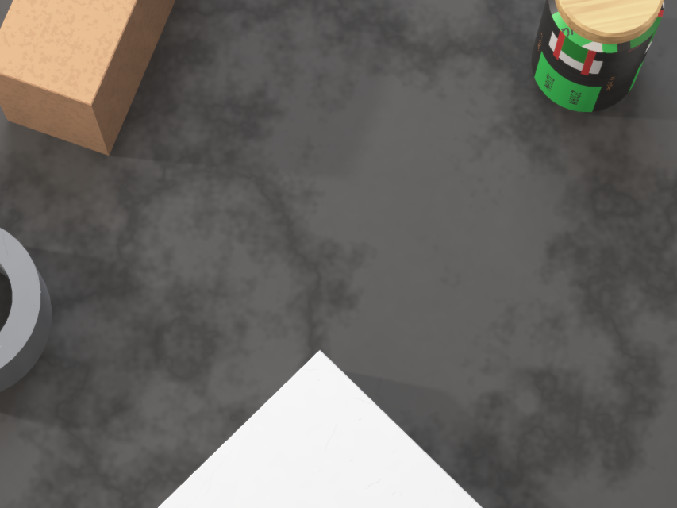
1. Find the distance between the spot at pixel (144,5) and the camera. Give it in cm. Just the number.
118.6
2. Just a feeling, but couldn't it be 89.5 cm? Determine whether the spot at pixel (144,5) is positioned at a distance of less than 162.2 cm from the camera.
yes
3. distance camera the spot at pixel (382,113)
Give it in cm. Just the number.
124.3
